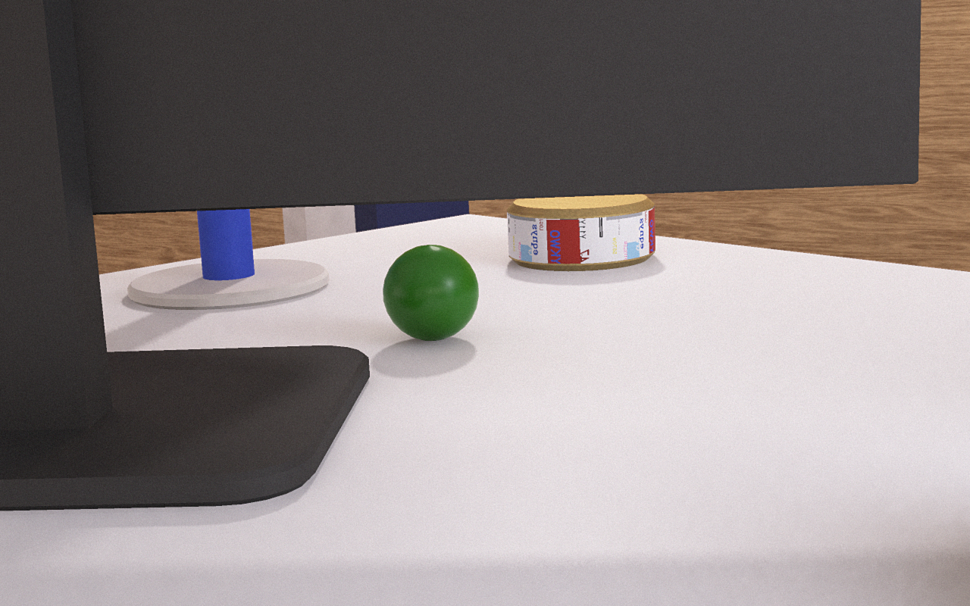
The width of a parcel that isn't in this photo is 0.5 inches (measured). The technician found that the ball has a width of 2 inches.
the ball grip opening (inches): 2
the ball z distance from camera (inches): 28.7
